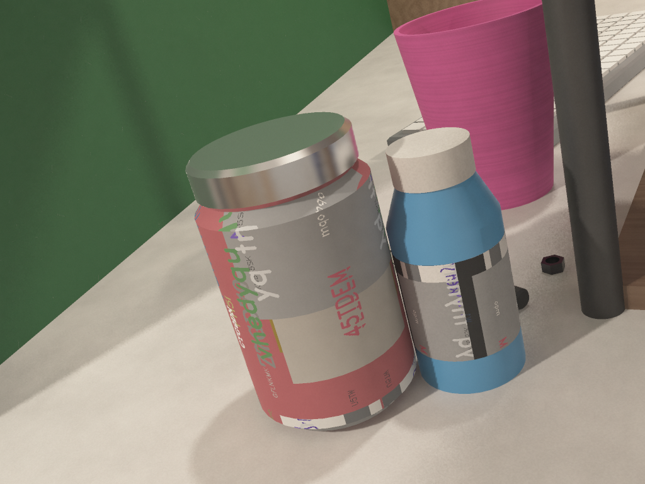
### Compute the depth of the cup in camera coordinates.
374 millimeters

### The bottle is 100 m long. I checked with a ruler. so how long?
Roughly 100 millimeters. The 100 m figure must have the wrong number or unit.

